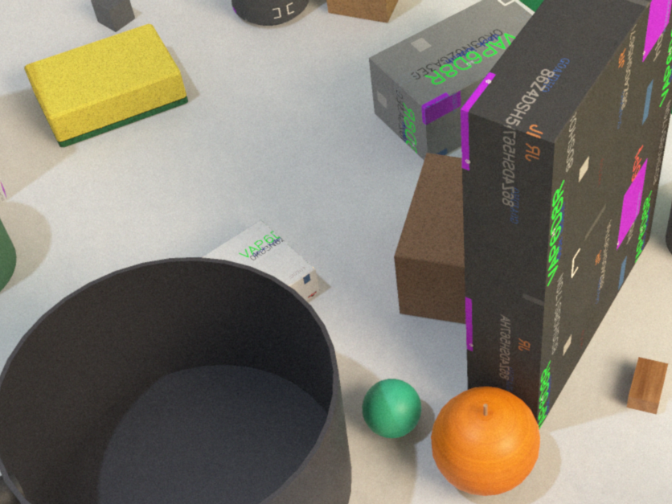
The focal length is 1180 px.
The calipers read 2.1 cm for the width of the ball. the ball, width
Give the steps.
Actual span: about 2.1 cm (your figure)
There's nothing to calculate: the width is 2.1 cm.
